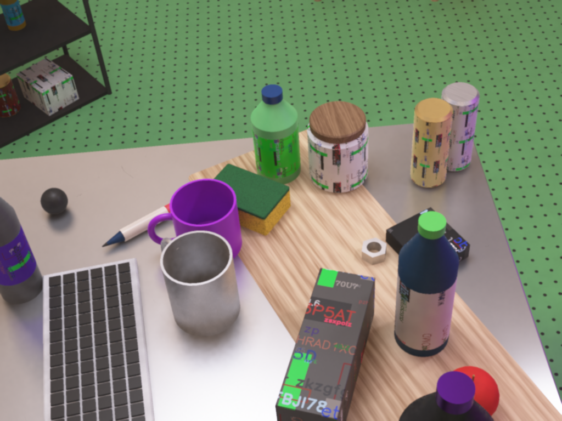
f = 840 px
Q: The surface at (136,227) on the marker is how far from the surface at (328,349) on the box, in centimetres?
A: 38cm.
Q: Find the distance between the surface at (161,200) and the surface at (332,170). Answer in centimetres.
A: 26.3cm.
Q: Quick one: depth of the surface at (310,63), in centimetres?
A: 253.4cm.
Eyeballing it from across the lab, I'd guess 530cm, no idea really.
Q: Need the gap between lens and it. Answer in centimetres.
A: 253.4cm.
